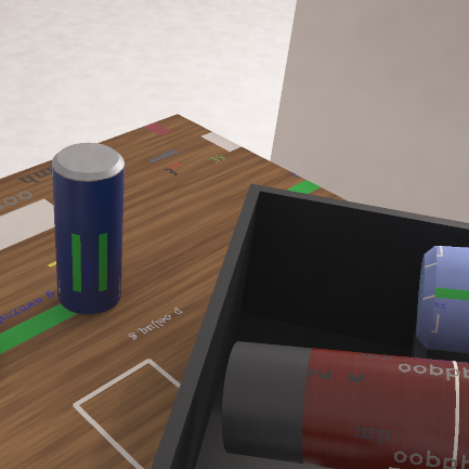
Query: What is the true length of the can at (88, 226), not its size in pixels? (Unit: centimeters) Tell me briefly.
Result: I'd put the can at (88, 226) at 13.8 centimeters.
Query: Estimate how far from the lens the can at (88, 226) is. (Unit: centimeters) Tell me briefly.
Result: Roughly 52.3 centimeters from the viewpoint.
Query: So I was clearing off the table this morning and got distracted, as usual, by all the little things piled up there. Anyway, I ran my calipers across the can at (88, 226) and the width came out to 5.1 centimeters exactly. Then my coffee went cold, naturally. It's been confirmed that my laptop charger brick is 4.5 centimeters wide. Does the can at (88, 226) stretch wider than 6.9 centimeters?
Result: No
